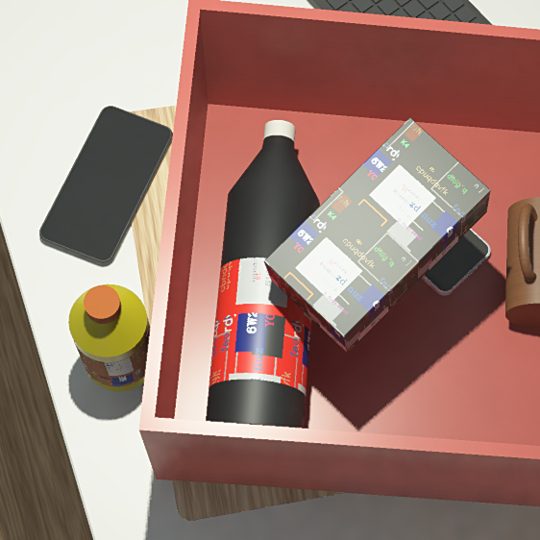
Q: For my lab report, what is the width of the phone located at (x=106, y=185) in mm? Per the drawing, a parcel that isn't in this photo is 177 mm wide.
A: about 78 mm
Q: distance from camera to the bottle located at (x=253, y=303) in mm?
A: about 1159 mm
